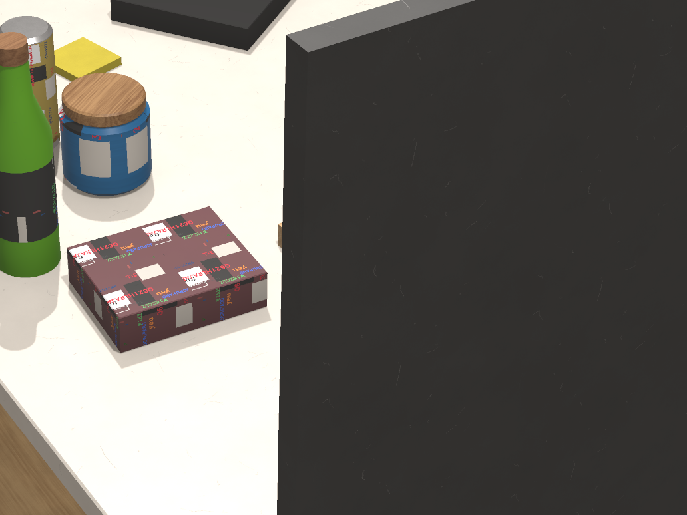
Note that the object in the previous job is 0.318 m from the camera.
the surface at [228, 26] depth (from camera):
1.986 m
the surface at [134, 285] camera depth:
1.586 m
